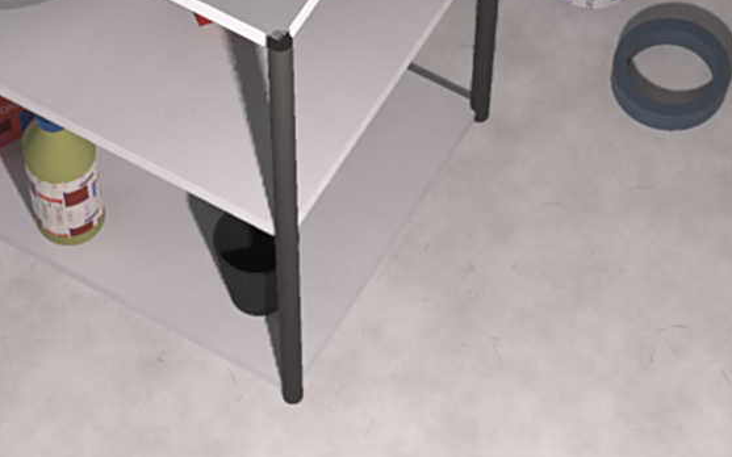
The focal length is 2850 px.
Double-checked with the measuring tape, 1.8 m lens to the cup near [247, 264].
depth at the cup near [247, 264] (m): 1.8
